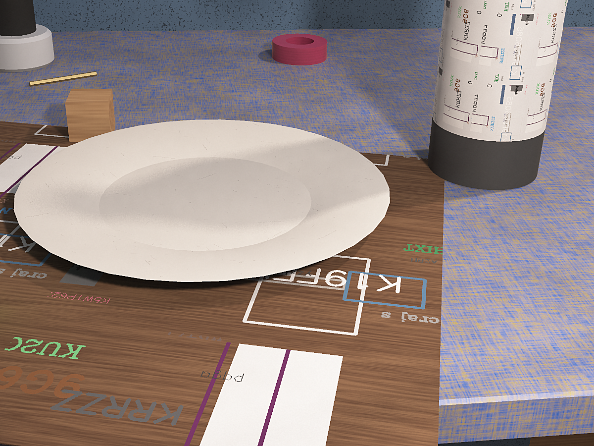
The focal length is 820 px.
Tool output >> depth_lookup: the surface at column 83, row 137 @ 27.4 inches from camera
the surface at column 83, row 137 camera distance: 27.4 inches
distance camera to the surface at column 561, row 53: 38.3 inches
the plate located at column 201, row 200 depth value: 23.4 inches
